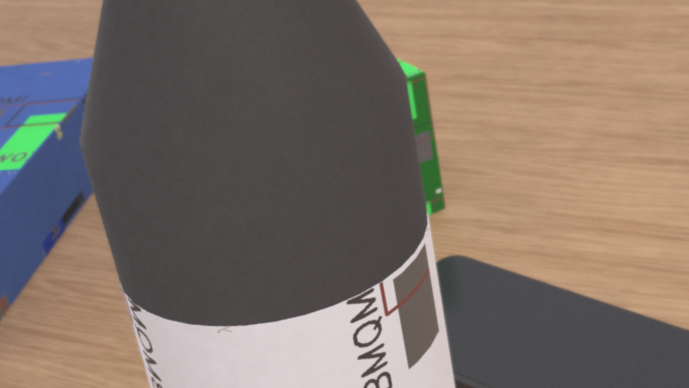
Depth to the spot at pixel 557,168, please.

Approximately 25.3 in.

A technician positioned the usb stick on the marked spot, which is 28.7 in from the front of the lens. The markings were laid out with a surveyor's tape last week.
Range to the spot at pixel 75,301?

Approximately 23.9 in.

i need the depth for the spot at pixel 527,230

Approximately 23.4 in.

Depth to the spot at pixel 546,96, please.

Approximately 28.5 in.

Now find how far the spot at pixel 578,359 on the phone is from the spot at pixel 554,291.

Approximately 2 in.

